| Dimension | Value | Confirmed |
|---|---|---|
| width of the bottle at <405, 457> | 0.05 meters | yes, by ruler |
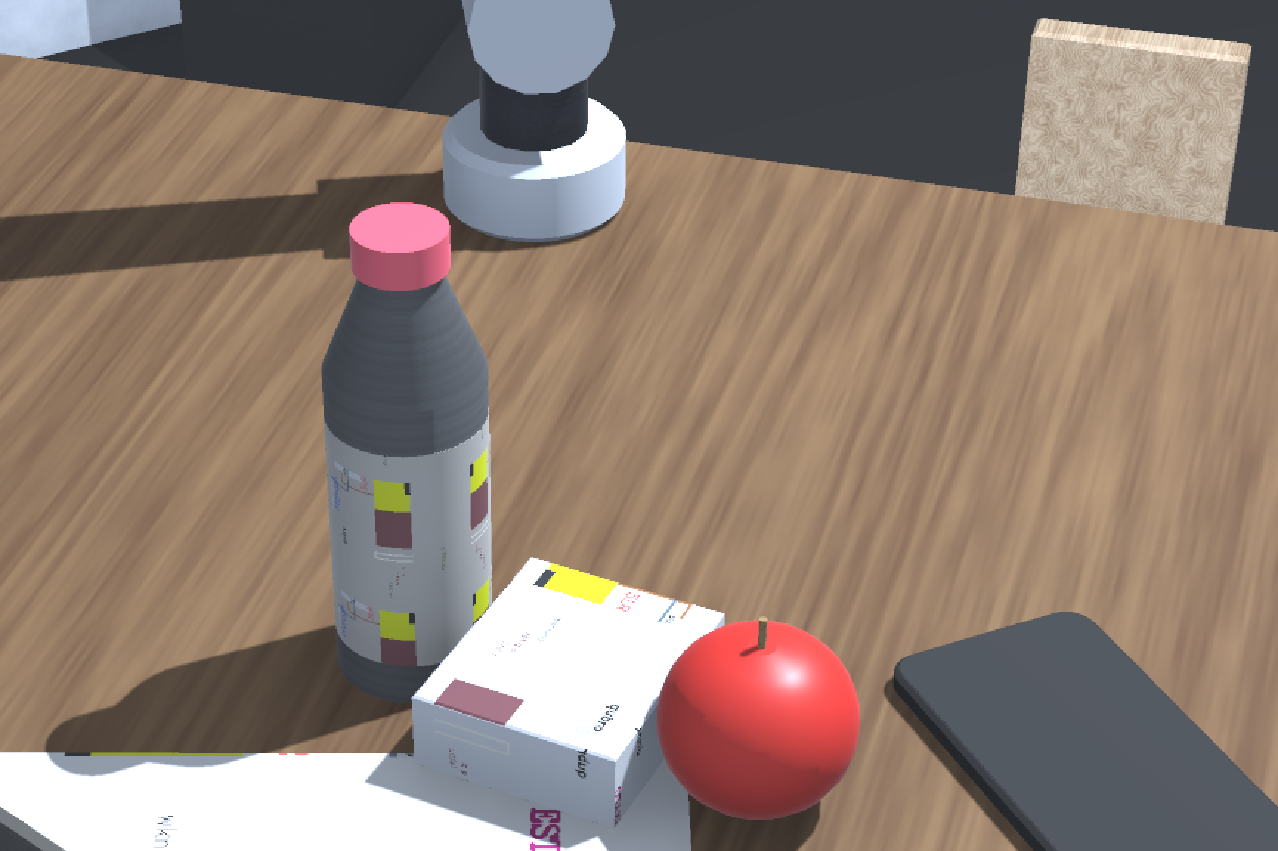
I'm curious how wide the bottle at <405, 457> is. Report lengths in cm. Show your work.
Physical size = 5.0 cm (from the question)
So the width is 5.0 cm.
